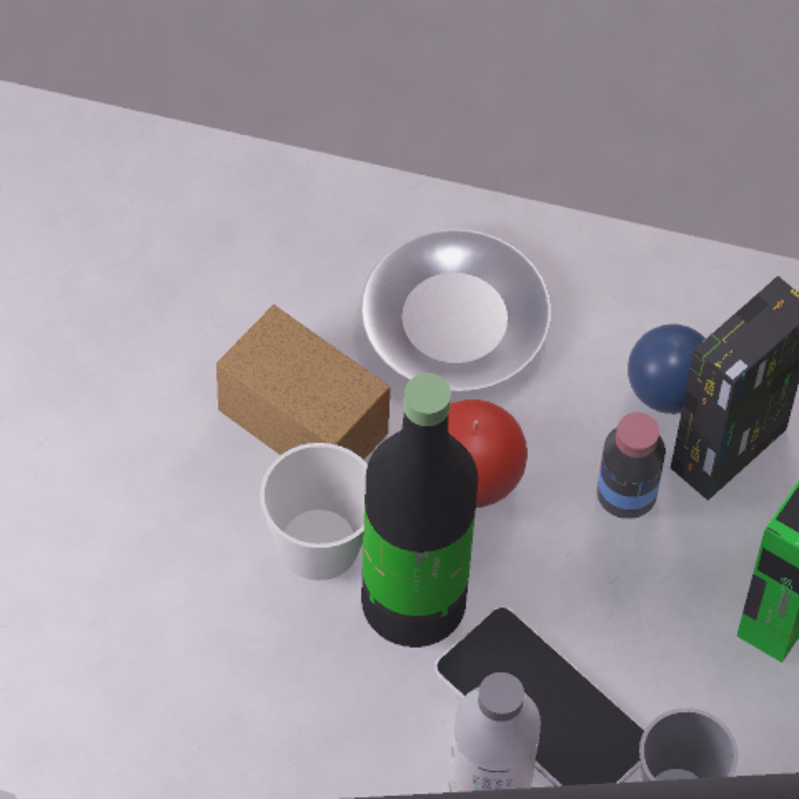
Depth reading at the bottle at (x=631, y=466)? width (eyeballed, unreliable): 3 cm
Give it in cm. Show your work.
True size ≈ 4.4 cm
Edges: (601, 460), (662, 470)
Size in pixels = sqrt((662 - 601)^2 + (470 - 460)^2) = 62 px
Focal length ≈ 3310 px
Depth = focal length * true size / size in pixels = 3310 * 4.4 / 62 = 234.9 cm
